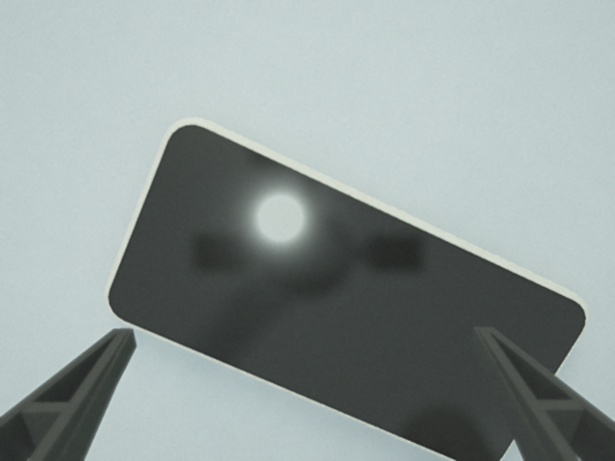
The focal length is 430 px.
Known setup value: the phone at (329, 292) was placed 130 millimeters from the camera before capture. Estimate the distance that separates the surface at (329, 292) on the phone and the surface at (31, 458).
84 millimeters
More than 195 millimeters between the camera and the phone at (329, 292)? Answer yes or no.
no
